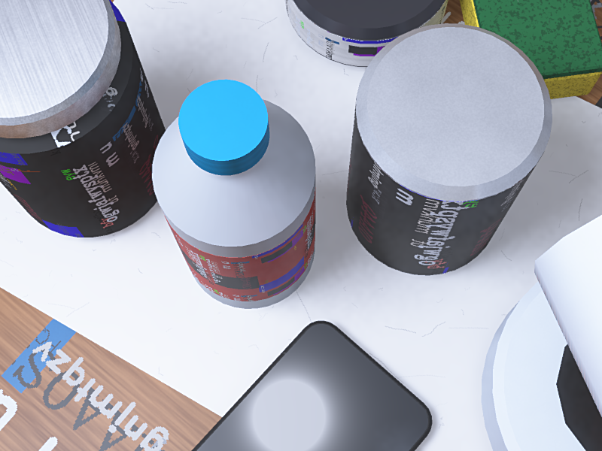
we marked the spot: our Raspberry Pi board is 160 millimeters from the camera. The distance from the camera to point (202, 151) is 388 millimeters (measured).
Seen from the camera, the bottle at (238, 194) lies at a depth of 414 millimeters.
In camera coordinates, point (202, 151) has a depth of 388 millimeters.
